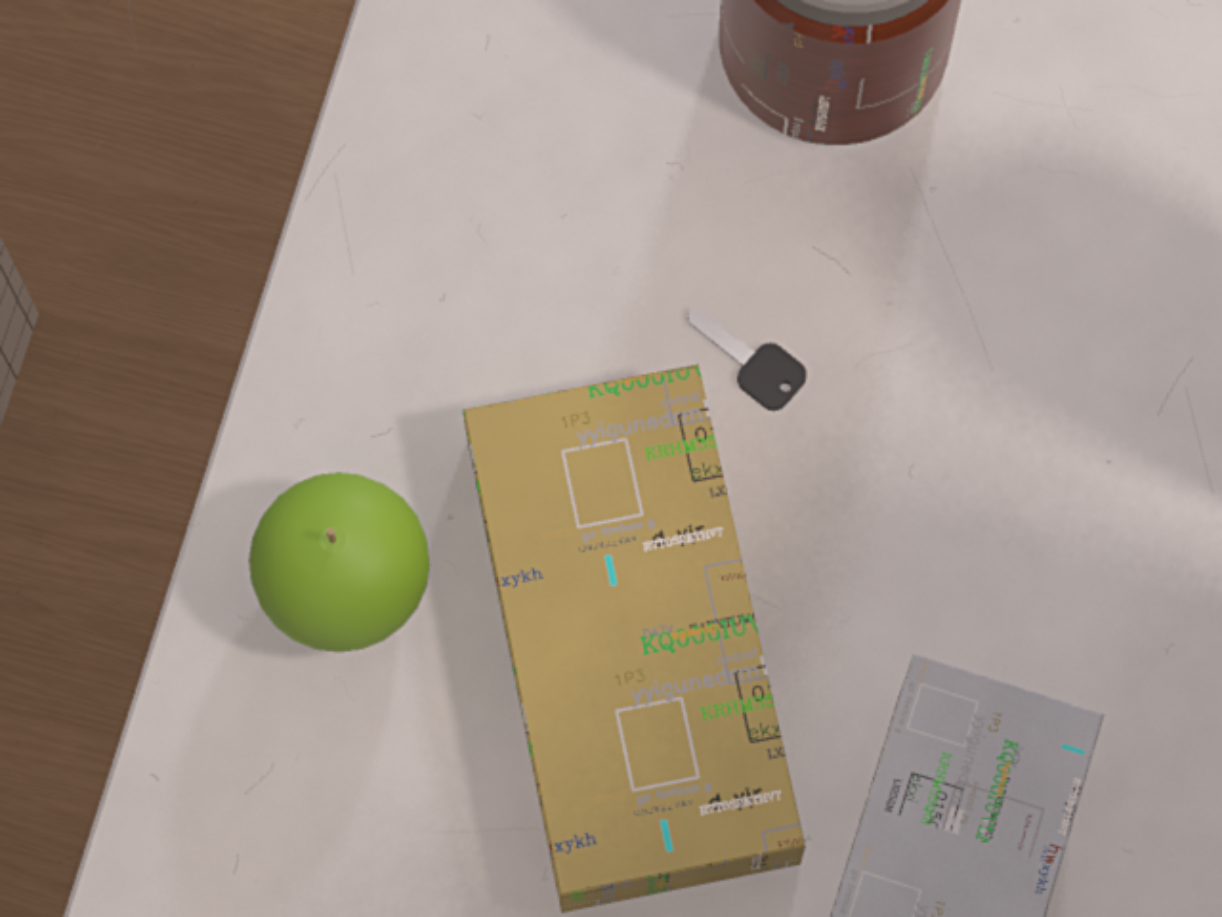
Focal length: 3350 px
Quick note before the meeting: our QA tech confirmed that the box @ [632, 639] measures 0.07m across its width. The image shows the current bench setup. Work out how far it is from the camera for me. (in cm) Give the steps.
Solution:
Physical size = 7.0 cm (given)
Opposite edges: (512, 661), (752, 613)
Size in the image = √((752 - 512)² + (661 - 613)²) = 245 px
Distance = focal length · physical size / size in the image = 3350 · 7.0 / 245 = 95.7 cm
